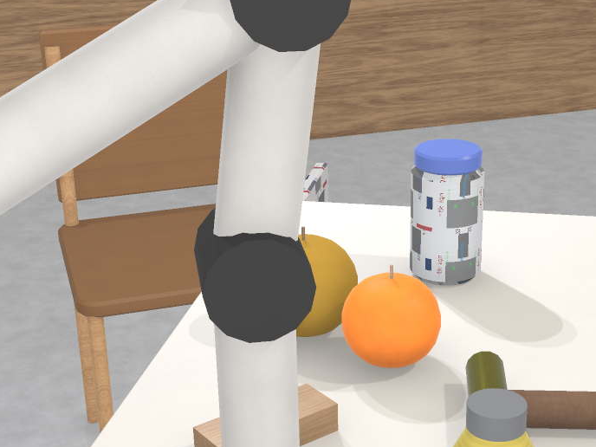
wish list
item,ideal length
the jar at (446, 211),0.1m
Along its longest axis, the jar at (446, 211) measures 0.12m.
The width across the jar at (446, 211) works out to 0.06m.
